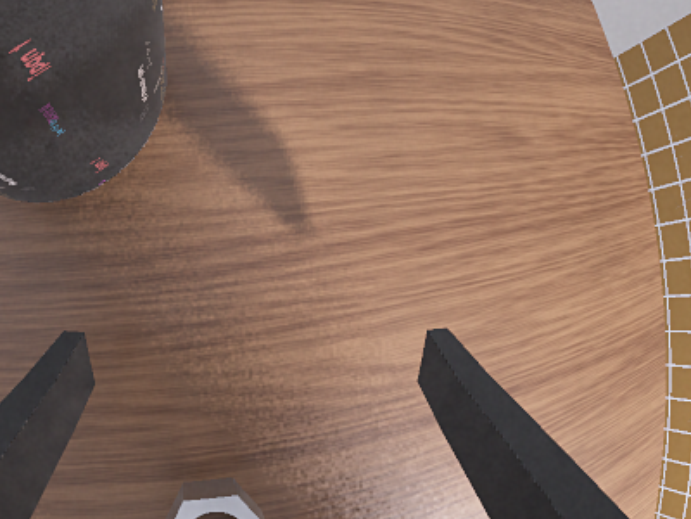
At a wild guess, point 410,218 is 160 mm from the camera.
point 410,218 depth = 152 mm
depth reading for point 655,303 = 196 mm
